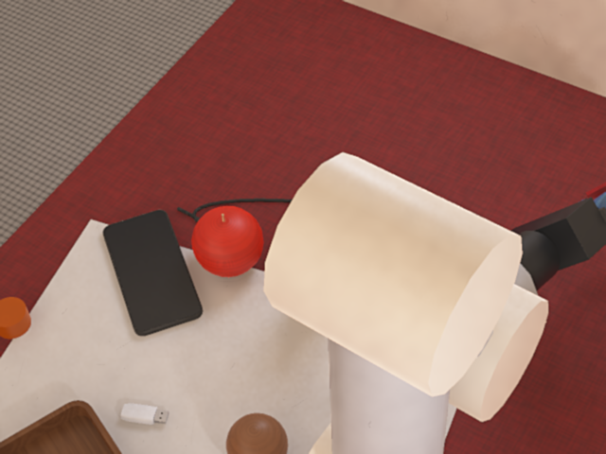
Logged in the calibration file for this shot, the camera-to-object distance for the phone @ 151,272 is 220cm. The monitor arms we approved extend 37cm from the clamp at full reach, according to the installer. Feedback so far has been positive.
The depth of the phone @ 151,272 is 220cm.
